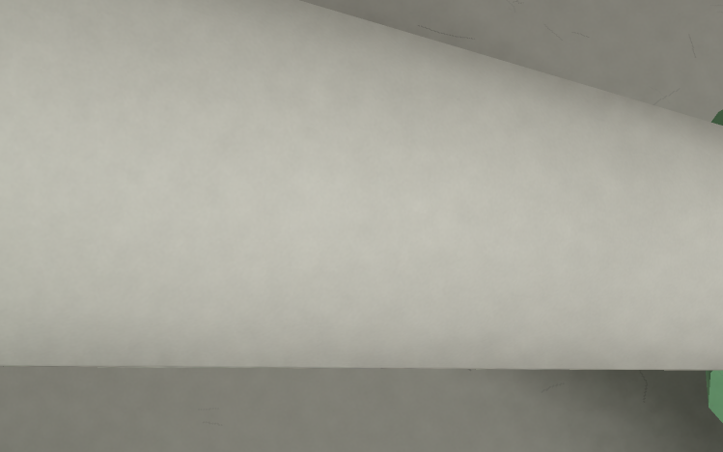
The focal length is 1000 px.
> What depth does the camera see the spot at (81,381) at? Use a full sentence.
The spot at (81,381) has a depth from the camera of 41.4 cm.
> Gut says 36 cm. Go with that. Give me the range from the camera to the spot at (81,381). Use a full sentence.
Seen from the camera, the spot at (81,381) lies at a depth of 41.4 cm.
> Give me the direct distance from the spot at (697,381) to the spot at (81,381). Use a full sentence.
The Euclidean distance from the spot at (697,381) to the spot at (81,381) measures 25.5 cm.
